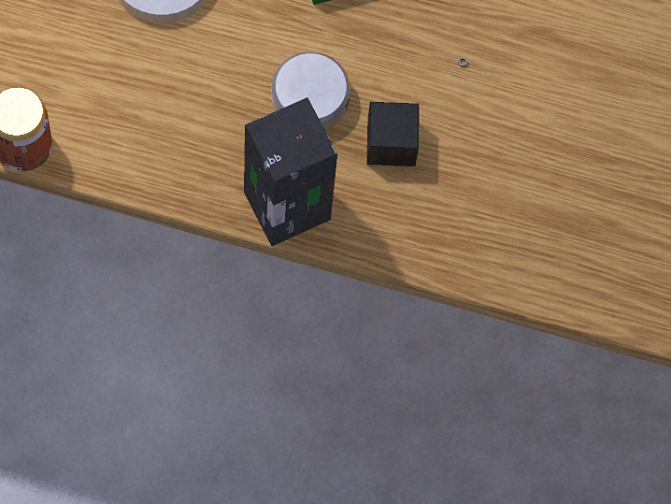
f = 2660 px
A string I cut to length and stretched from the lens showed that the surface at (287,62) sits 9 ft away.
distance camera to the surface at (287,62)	9 ft
